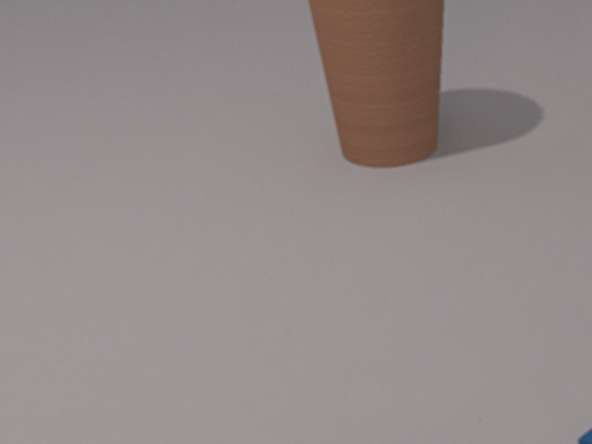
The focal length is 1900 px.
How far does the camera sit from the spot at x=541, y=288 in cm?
94.4 centimetres
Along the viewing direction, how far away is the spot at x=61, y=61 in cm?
131.6 centimetres
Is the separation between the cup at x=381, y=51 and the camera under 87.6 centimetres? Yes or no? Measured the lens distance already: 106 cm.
no
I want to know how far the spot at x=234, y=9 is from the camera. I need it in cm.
138.4 centimetres
